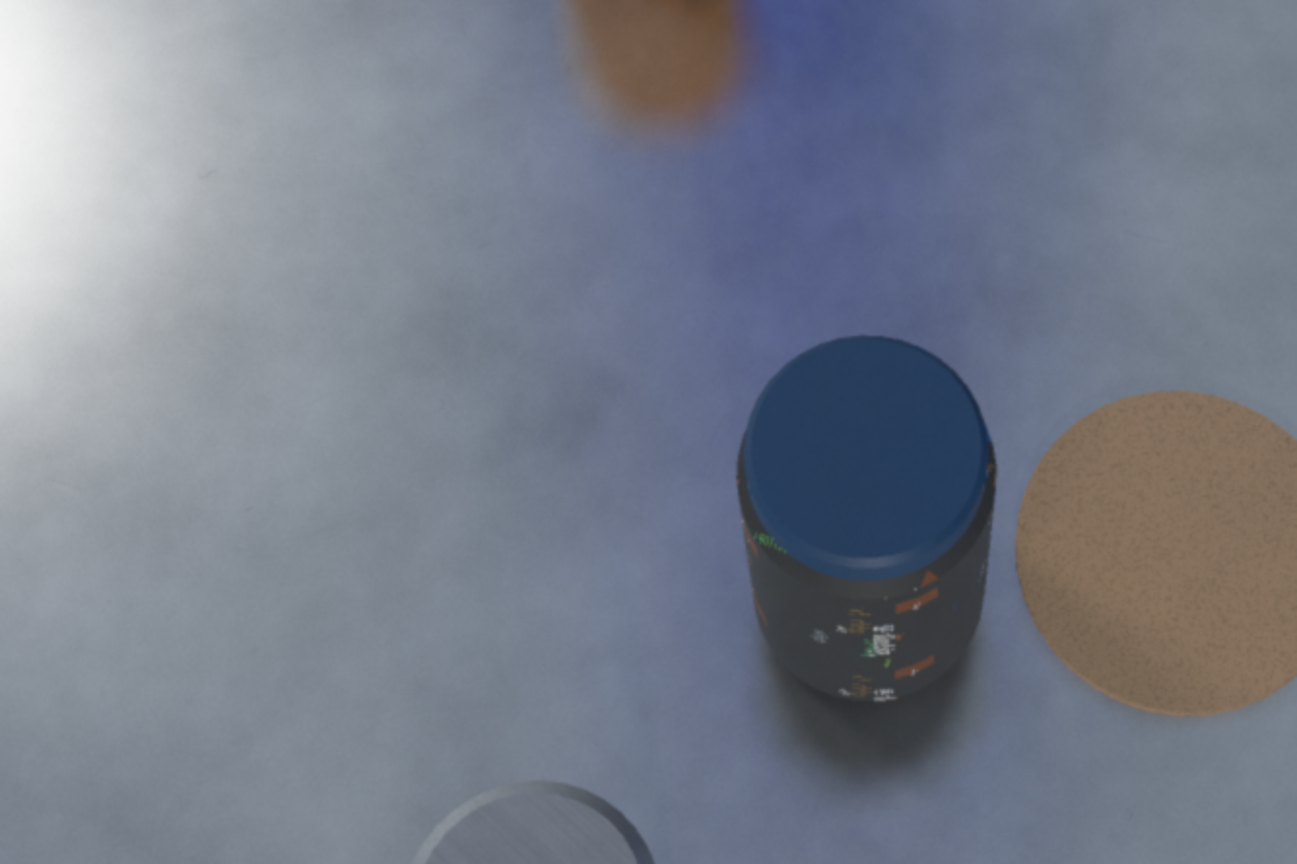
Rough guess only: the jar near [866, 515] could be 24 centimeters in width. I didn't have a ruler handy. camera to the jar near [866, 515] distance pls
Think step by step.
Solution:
True size ≈ 6.7 cm
Edge pixels: (742, 518), (991, 518)
Apparent size = 991 - 742 = 249 px
Focal length ≈ 2710 px
Depth = focal length * true size / apparent size = 2710 * 6.7 / 249 = 72.9 cm
